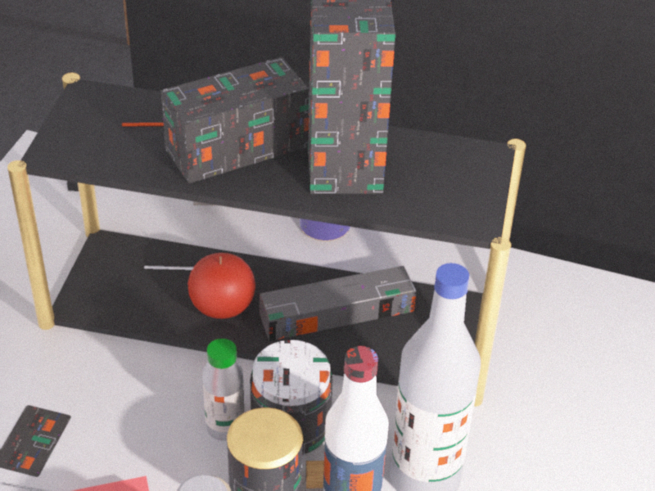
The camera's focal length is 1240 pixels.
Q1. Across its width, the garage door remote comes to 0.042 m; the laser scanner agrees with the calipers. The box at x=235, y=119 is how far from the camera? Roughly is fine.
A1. 1.3 m.

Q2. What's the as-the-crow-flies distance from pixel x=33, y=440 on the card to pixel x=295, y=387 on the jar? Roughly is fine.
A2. 0.3 m.

